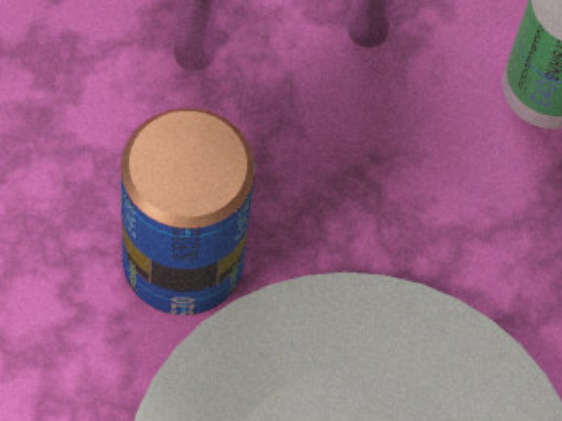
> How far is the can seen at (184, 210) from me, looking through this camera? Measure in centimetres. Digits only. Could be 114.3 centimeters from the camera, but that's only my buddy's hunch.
97.5
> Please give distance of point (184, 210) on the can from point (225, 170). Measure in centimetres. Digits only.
3
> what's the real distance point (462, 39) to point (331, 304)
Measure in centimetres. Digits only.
19.1
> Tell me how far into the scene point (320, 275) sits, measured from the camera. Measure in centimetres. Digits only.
108
